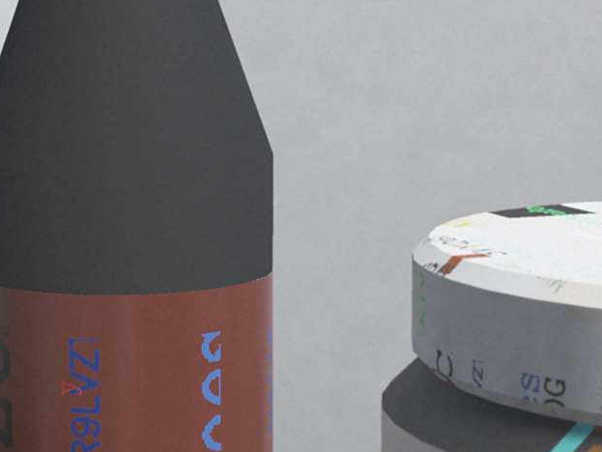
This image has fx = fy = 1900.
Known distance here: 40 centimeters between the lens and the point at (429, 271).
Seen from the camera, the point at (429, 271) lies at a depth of 40 centimeters.
